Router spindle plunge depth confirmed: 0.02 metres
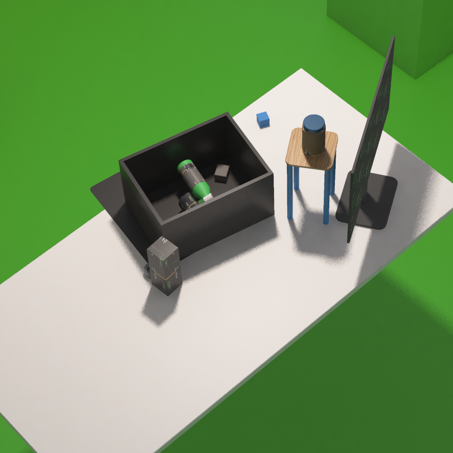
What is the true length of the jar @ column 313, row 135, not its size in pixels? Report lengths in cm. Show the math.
Distance from the camera ≈ 412.9 cm
Edge pixels: (313, 114), (313, 156)
Size in the image = 156 − 114 = 42 px
Focal length ≈ 1340 px
Actual size = distance from the camera × size in the image ÷ focal length = 412.9 × 42 ÷ 1340 = 12.9 cm
